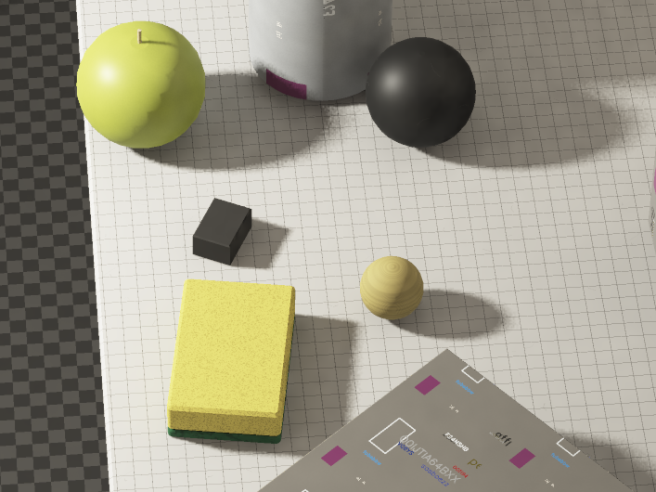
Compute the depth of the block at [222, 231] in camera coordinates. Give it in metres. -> ~2.39 m
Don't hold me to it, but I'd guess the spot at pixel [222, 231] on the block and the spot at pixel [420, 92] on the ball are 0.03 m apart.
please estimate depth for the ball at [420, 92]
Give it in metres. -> ~2.41 m
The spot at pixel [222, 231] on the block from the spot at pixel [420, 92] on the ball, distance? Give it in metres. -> ~0.15 m
